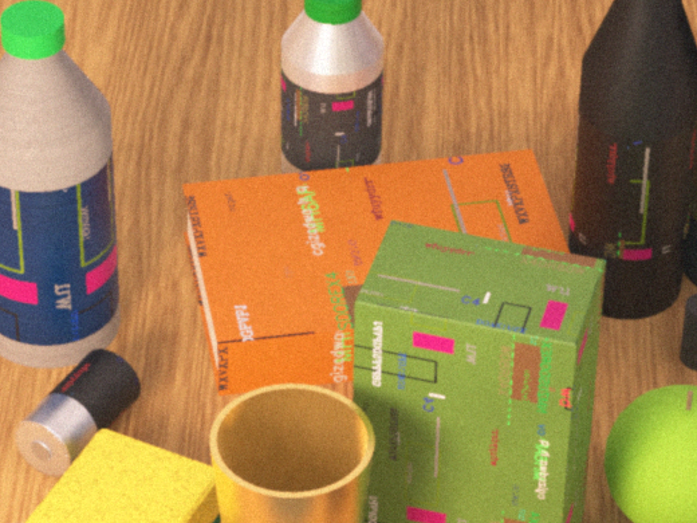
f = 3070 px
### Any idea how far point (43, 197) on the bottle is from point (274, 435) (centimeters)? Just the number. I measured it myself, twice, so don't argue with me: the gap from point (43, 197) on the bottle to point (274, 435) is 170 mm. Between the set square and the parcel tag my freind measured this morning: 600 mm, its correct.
17

